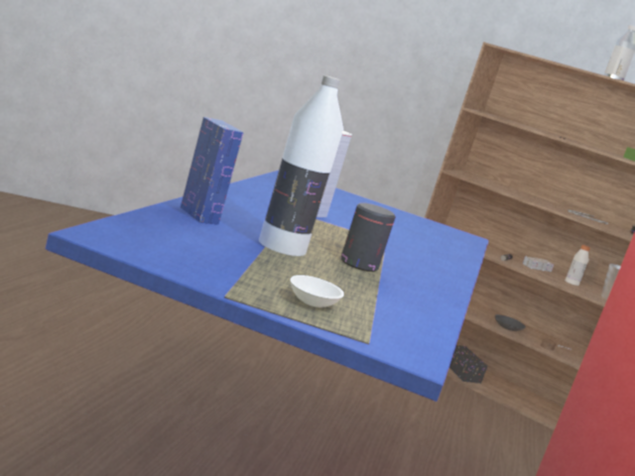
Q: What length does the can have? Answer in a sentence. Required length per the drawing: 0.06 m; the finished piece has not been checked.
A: The span of the can along its longest direction is 0.12 m.
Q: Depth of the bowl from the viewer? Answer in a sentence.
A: Along the camera's viewing axis, the bowl is 1.2 m out.
